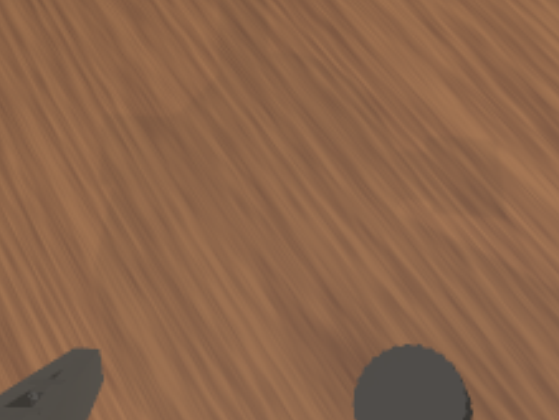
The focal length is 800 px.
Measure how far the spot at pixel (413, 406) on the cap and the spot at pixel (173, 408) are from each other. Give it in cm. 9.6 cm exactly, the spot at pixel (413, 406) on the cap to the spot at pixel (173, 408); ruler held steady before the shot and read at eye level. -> 9.6 cm
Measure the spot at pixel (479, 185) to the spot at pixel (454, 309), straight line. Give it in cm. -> about 4.8 cm
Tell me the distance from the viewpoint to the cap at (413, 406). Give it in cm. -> about 23.9 cm
